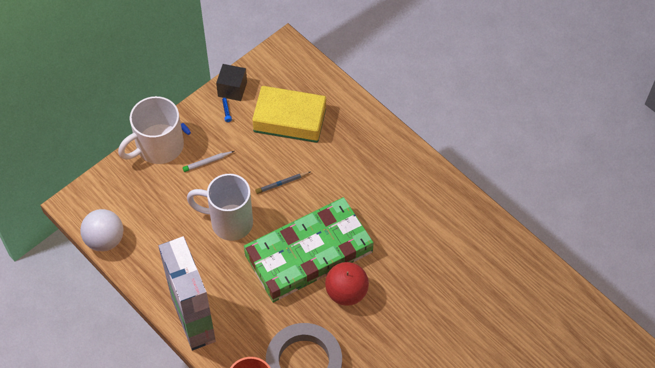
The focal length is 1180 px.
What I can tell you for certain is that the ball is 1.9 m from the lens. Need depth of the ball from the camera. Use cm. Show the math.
Distance from the camera ≈ 190.0 cm (as stated)
Answer: 190.0 cm
